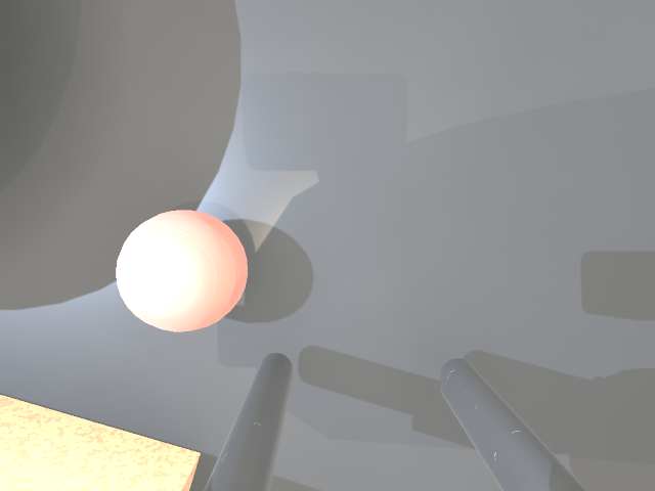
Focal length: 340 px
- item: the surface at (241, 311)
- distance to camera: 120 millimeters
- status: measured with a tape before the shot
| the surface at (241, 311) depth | 120 millimeters |
